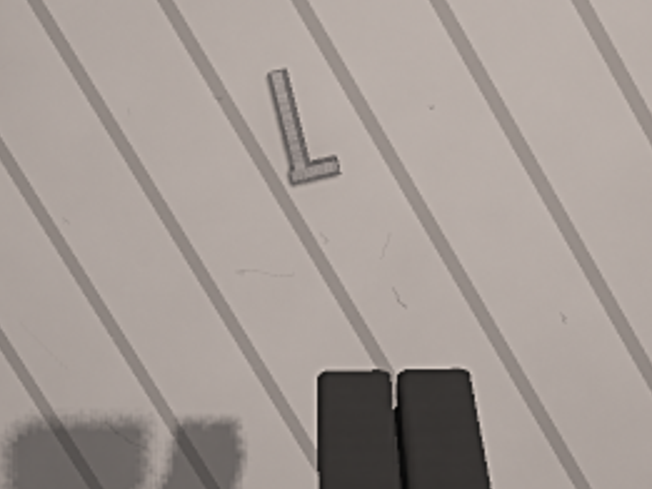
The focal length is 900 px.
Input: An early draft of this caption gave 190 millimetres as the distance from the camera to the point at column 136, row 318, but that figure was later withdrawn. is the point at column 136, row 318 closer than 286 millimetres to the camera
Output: no
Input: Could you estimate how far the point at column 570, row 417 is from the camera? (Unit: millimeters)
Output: Depth: 386 millimetres.
